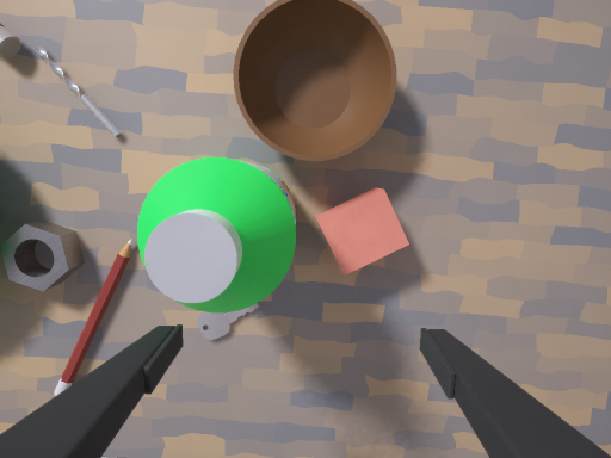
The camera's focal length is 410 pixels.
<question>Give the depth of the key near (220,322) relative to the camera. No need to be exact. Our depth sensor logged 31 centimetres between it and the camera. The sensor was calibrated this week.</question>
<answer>I'll go with the given 31 centimetres.</answer>
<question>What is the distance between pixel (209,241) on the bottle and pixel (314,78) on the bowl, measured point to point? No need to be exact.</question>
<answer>18 centimetres</answer>
